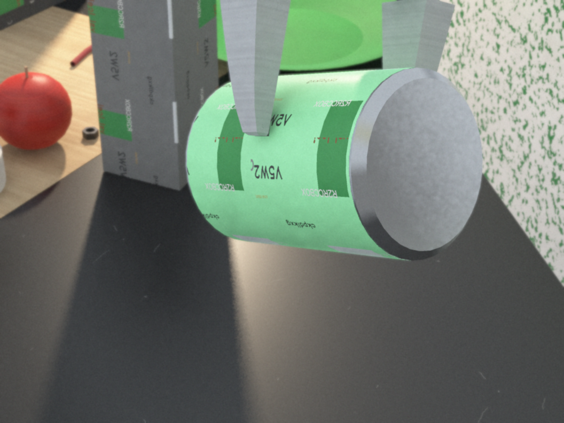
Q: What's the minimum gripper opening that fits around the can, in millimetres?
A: 71 millimetres
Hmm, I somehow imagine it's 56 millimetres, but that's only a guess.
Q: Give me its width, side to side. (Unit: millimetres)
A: 71 millimetres
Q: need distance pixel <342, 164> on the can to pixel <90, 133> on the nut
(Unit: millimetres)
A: 615 millimetres
